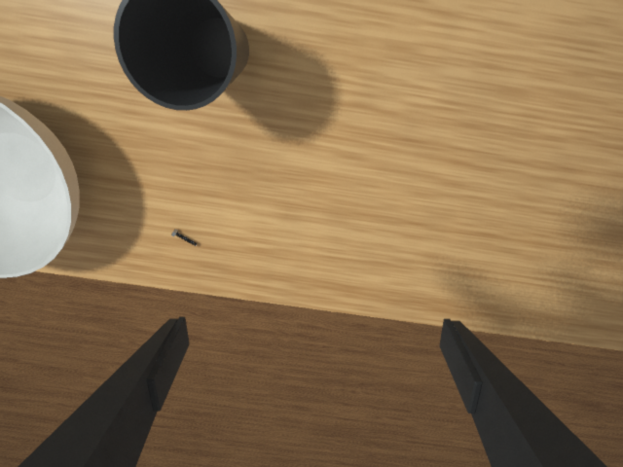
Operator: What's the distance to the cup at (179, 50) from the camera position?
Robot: 31.9 cm.
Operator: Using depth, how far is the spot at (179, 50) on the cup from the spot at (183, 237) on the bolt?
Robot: 18.1 cm.
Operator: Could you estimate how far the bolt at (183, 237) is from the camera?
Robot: 41.4 cm.
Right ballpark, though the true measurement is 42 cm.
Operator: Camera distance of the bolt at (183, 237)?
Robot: 42 cm.
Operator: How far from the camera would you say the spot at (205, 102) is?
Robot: 25.7 cm.
